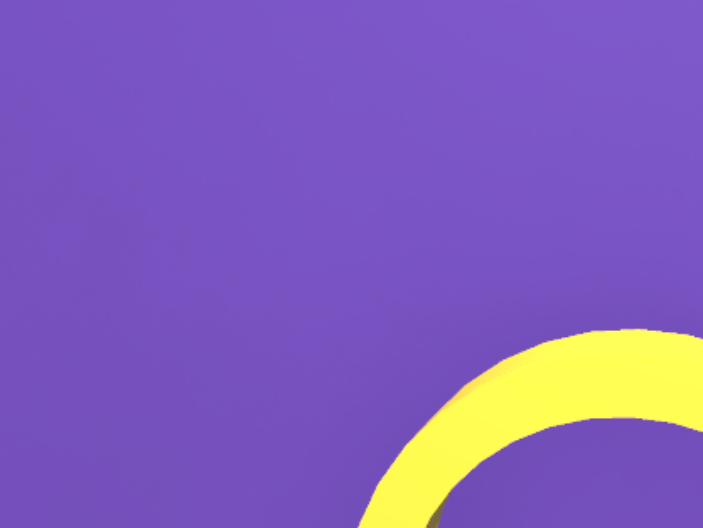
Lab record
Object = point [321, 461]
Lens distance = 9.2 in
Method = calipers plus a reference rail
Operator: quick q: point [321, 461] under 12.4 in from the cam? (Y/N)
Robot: Y
